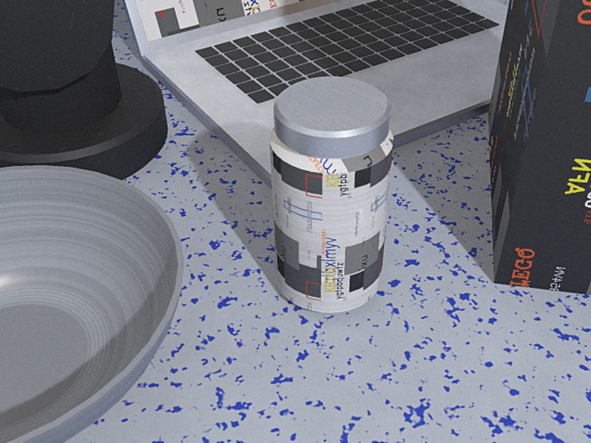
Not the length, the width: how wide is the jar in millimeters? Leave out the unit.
59
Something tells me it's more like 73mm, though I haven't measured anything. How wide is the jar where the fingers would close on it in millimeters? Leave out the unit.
59
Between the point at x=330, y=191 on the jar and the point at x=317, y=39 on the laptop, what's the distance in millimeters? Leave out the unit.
341
